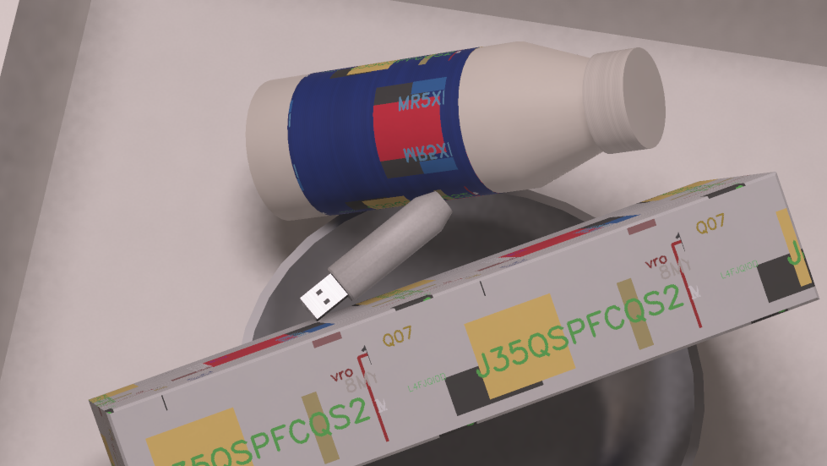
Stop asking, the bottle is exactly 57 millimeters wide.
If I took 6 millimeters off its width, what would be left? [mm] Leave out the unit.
51
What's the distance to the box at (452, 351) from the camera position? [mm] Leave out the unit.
1189
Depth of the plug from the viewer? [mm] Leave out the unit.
1274
